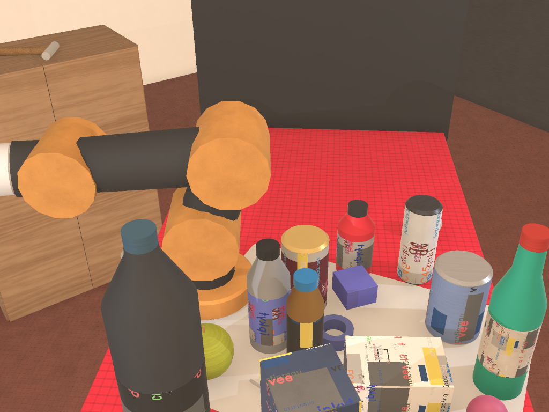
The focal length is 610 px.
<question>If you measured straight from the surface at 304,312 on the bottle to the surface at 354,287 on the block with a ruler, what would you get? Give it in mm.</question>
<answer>It's about 160 millimeters.</answer>
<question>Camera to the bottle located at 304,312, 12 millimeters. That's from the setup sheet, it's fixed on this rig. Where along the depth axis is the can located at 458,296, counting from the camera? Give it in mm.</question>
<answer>Roughly 771 millimeters.</answer>
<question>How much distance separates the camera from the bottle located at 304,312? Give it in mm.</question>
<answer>12 millimeters can't be right. It looks like about 734 millimeters.</answer>
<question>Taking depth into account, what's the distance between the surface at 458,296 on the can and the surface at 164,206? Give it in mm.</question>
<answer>Just about 2230 millimeters.</answer>
